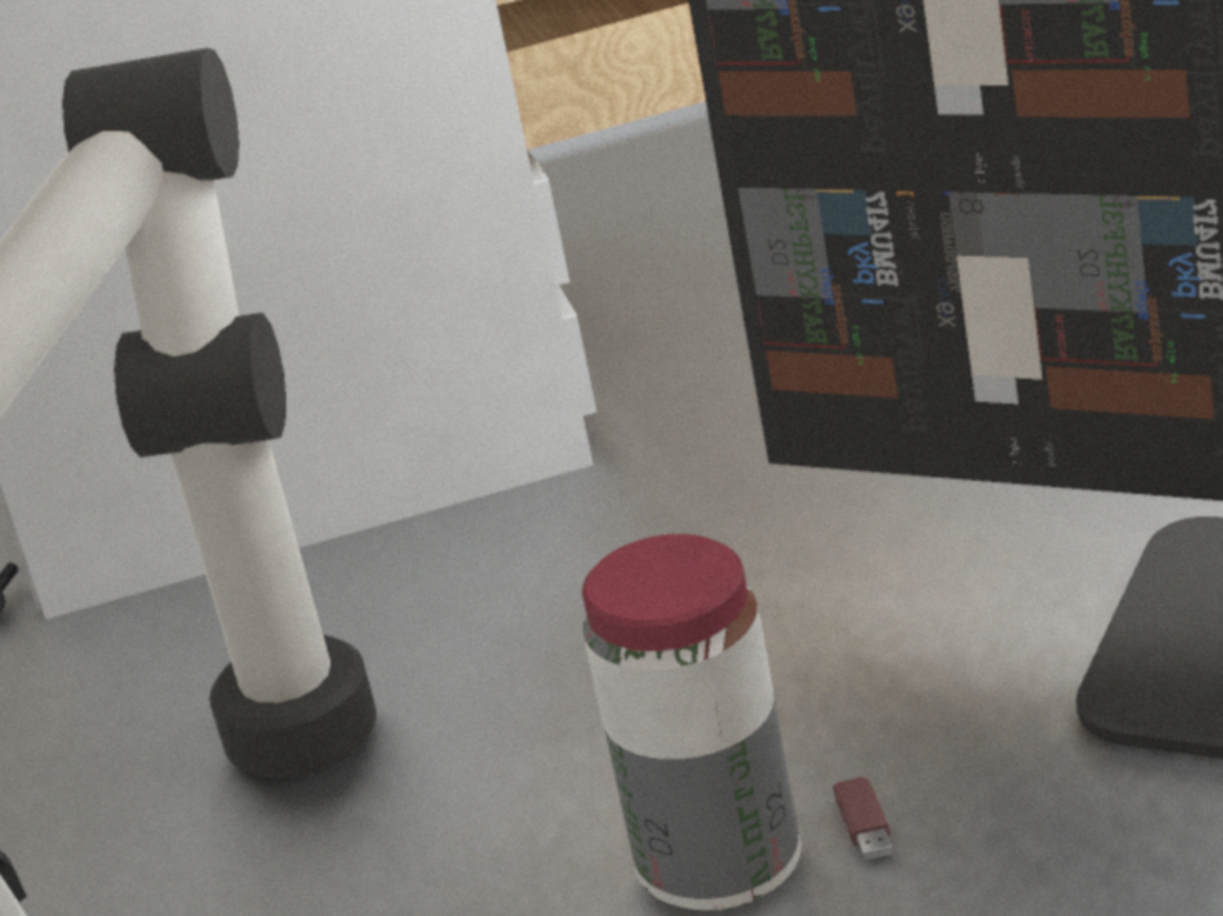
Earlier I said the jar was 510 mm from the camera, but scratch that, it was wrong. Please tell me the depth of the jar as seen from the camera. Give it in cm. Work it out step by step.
Actual size ≈ 15.6 cm
Edges: (653, 536), (728, 908)
Apparent size = √((728 - 653)² + (908 - 536)²) = 379 px
Focal length ≈ 2510 px
Depth = focal length · actual size / apparent size = 2510 · 15.6 / 379 = 103.3 cm
